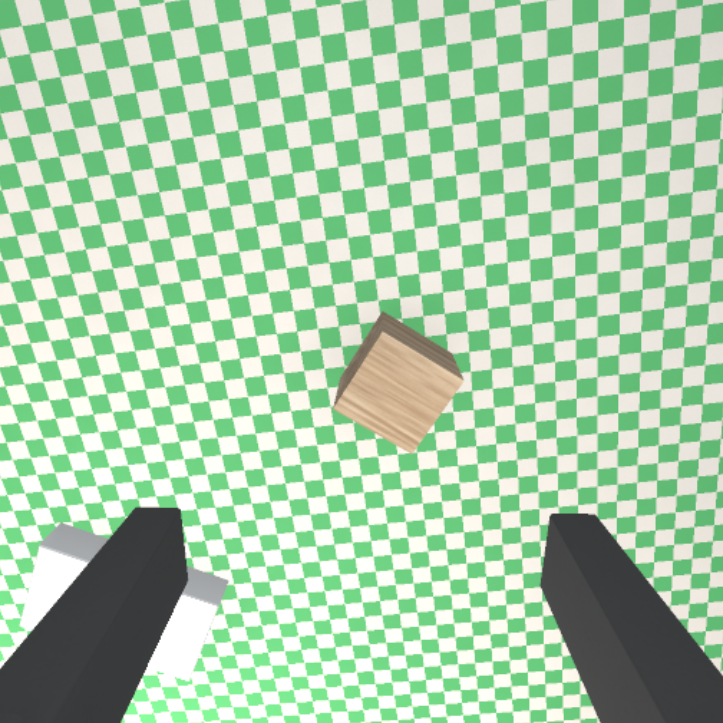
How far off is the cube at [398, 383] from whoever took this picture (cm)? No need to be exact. 23
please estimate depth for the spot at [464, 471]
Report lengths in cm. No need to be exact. 28
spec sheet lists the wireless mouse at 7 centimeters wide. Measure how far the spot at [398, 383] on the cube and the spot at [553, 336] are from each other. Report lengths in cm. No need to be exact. 9
